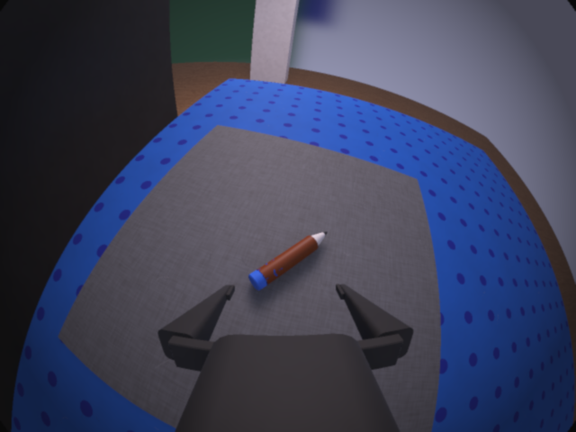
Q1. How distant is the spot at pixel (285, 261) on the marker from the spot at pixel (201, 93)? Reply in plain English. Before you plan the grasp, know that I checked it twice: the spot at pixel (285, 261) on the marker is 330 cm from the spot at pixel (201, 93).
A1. In the real scene, the spot at pixel (285, 261) on the marker and the spot at pixel (201, 93) are separated by 330 cm, point to point.

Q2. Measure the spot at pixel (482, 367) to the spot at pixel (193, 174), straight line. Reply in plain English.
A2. The spot at pixel (482, 367) and the spot at pixel (193, 174) are 52.2 cm apart.

